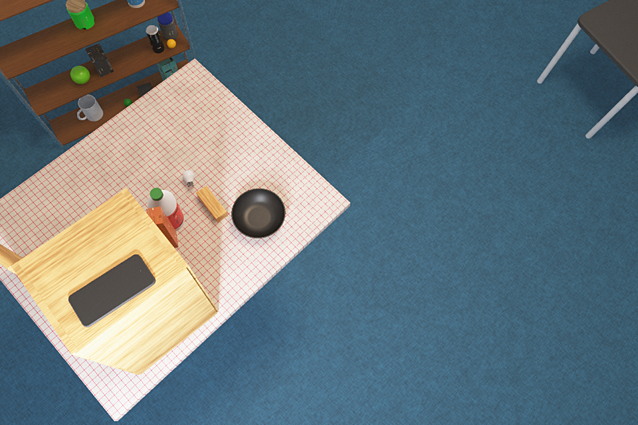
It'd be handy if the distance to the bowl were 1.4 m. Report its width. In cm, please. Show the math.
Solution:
Depth ≈ 146.7 cm
Endpoints: (231, 213), (285, 213)
Apparent span = 285 − 231 = 54 px
Focal length ≈ 530 px
True span = depth × apparent span ÷ focal length = 146.7 × 54 ÷ 530 = 14.9 cm
